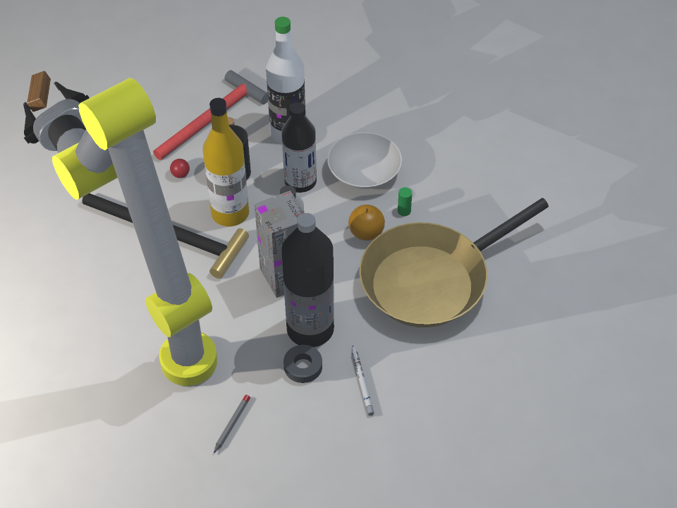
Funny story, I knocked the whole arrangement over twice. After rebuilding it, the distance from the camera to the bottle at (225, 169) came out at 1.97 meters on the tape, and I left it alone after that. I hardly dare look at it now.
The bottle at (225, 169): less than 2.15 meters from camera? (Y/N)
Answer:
Y.
